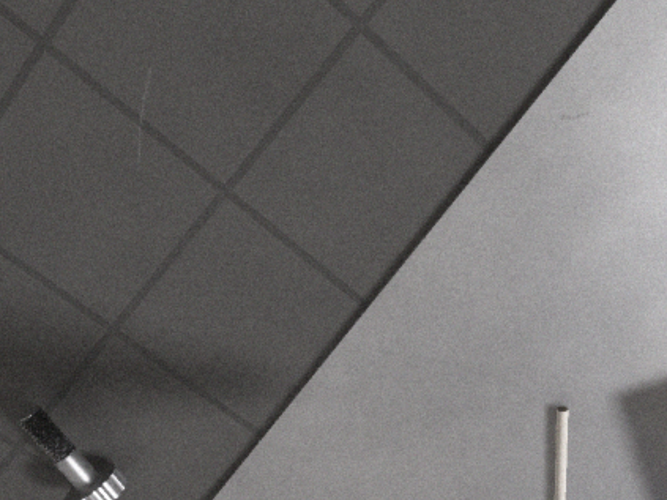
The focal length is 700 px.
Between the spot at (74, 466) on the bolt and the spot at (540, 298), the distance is 6 inches.
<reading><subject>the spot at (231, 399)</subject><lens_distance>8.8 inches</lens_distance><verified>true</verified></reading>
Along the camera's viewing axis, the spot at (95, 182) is 8 inches out.
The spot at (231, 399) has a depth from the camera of 8.8 inches.
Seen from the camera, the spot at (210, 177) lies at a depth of 7.9 inches.
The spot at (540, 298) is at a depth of 7.9 inches.
